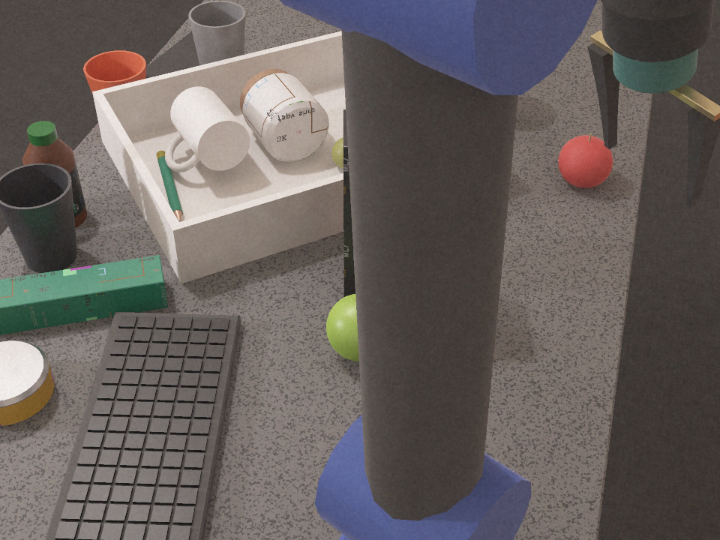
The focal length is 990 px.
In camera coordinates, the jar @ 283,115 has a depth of 1184 millimeters.
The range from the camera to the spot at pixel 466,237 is 485 millimeters.
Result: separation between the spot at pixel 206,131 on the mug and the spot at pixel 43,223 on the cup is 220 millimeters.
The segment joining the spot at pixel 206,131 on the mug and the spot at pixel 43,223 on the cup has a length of 220 millimeters.
